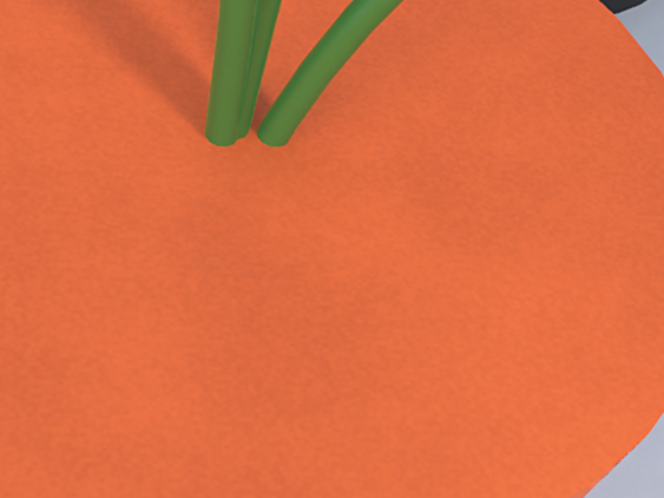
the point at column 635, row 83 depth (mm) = 208
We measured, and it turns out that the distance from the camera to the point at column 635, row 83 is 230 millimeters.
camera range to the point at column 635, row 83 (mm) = 230
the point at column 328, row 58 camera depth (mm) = 196
